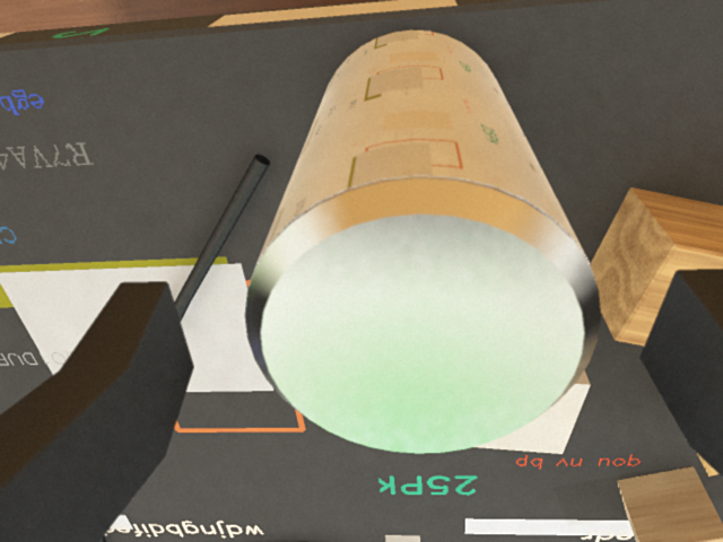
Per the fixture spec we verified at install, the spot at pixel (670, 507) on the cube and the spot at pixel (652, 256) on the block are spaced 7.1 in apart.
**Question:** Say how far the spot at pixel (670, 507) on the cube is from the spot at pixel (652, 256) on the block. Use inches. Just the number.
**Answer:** 7.1

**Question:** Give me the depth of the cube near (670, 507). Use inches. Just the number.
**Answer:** 11.4

